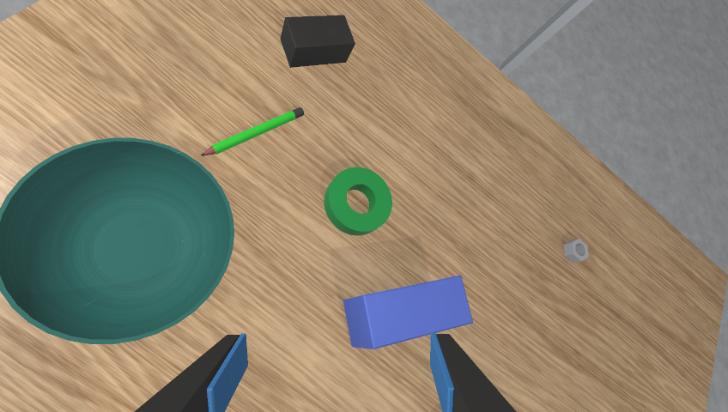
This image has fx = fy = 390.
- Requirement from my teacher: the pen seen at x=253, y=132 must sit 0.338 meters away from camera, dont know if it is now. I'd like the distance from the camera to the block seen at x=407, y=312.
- 0.344 meters
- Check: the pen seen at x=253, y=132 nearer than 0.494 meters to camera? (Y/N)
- Y
